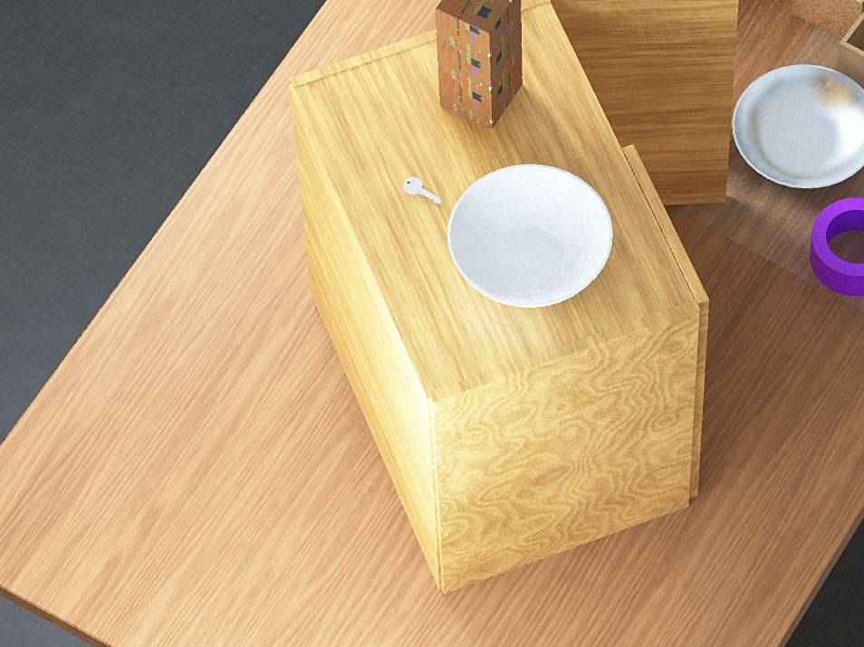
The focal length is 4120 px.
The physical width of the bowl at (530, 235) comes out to 0.17 metres.
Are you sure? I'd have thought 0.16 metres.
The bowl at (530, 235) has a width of 0.17 metres.
